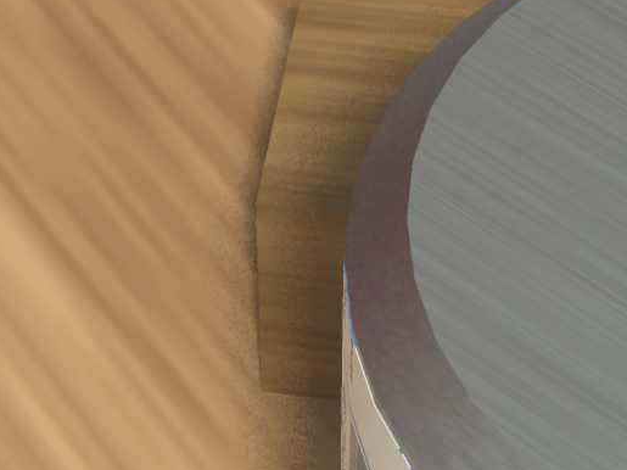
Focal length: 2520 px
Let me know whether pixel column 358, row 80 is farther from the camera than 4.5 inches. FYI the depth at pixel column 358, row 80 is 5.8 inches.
yep
